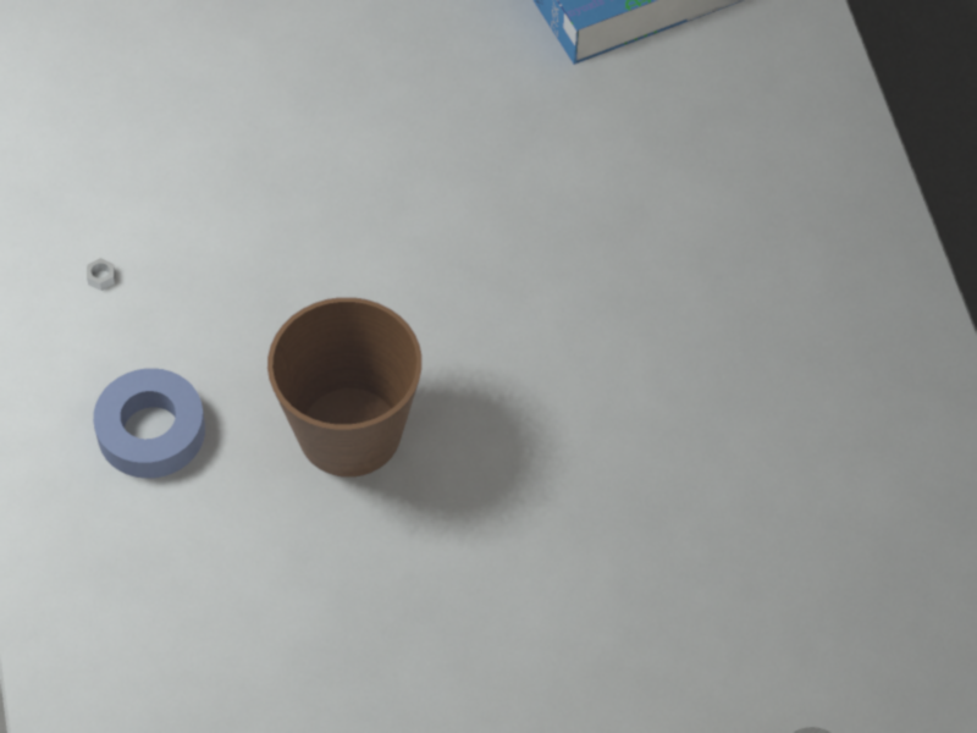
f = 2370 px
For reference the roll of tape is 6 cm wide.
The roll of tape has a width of 6 cm.
